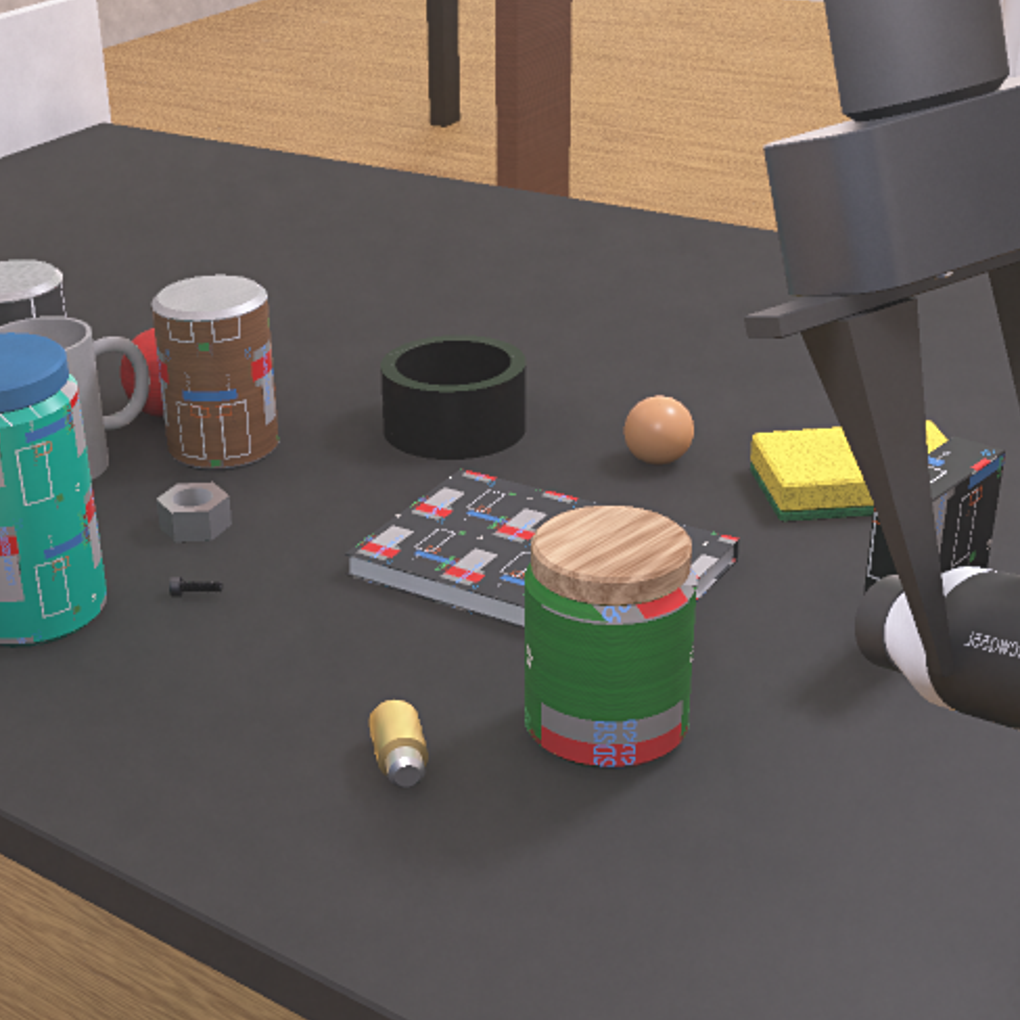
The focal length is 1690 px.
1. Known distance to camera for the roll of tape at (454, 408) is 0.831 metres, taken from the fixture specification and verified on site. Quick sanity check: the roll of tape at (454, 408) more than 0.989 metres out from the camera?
No.
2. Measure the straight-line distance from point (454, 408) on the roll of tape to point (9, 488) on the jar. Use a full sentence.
In the real scene, point (454, 408) on the roll of tape and point (9, 488) on the jar are separated by 0.252 metres, point to point.
